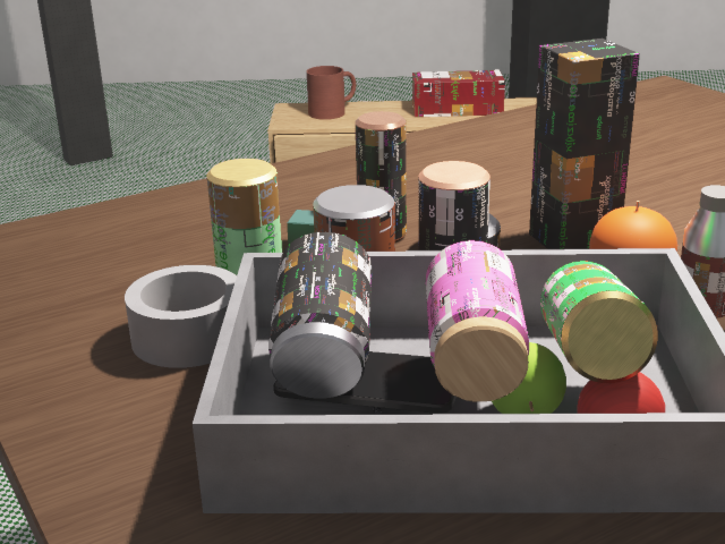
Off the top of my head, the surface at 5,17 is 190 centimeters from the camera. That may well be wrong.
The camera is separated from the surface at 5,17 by 390.5 centimeters.
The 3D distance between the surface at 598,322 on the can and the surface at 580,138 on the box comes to 34 centimeters.
